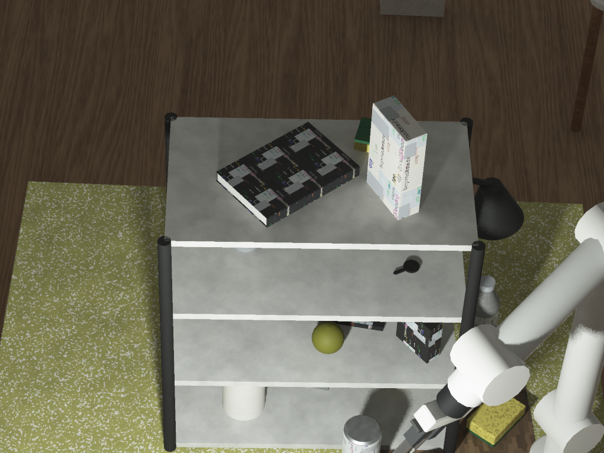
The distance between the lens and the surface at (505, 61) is 5.38 m.
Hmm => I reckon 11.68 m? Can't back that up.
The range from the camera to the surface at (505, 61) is 5.38 m.
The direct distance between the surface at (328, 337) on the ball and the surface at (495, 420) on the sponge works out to 0.37 m.
